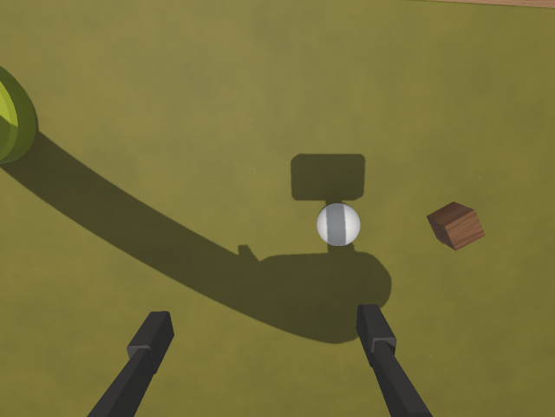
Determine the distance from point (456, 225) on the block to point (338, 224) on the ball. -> 4.4 in
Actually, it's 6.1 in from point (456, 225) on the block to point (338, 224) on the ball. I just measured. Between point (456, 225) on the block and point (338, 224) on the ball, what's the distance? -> 6.1 in
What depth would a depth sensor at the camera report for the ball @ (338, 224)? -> 12.1 in
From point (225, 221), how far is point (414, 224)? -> 10.6 in
